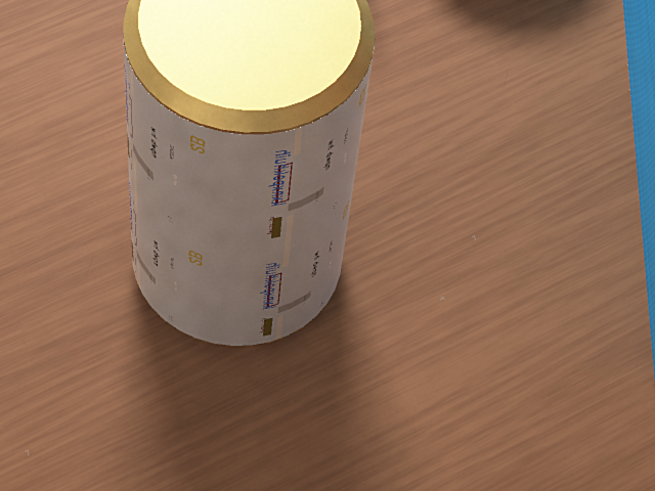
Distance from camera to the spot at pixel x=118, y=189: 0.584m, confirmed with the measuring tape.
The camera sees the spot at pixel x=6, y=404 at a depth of 0.541m.
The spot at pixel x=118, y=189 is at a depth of 0.584m.
